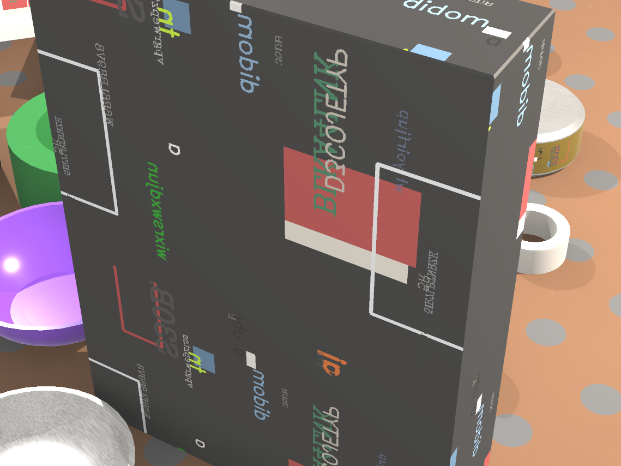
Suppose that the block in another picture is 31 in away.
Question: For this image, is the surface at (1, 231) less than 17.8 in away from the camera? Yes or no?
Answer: No.

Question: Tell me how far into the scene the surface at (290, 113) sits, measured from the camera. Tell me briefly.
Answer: Approximately 17 in.

